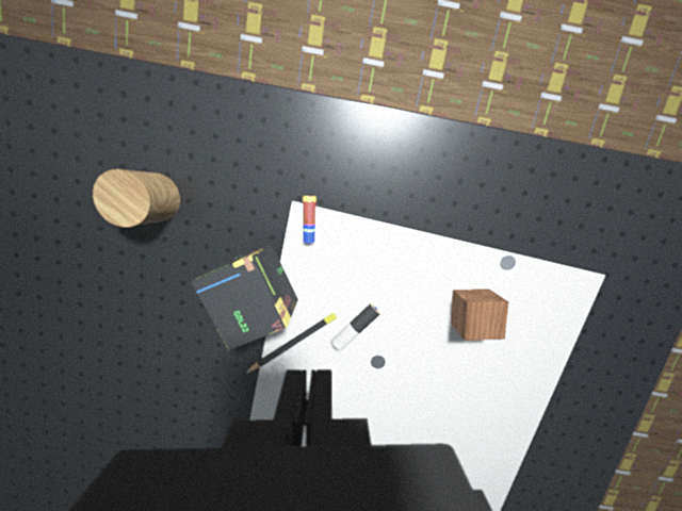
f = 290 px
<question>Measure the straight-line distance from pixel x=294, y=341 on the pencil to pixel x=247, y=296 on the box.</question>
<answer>10.8 cm</answer>
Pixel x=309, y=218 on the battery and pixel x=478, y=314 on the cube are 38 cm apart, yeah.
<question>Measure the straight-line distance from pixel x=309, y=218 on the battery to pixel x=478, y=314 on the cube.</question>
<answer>38 cm</answer>
